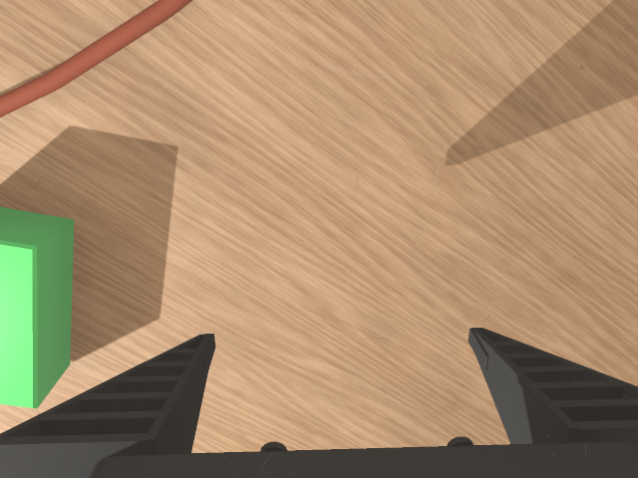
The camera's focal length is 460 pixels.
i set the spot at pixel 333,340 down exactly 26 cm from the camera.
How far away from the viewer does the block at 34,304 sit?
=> 20 cm from the camera.
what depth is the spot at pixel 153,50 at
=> It's 20 cm away.
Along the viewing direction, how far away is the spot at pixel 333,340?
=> 26 cm from the camera.
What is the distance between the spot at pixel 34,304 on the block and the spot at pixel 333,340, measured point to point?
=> I get 15 cm.
